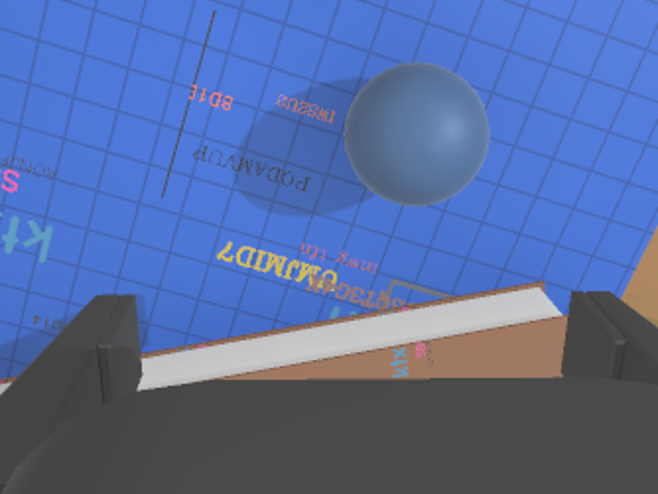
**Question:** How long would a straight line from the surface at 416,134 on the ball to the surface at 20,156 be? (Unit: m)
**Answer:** 0.121 m

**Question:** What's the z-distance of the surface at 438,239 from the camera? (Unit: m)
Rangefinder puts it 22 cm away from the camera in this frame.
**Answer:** 0.22 m

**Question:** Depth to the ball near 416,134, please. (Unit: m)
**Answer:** 0.167 m

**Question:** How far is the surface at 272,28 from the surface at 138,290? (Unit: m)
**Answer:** 0.094 m

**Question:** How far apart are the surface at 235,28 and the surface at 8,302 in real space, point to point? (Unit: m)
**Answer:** 0.115 m

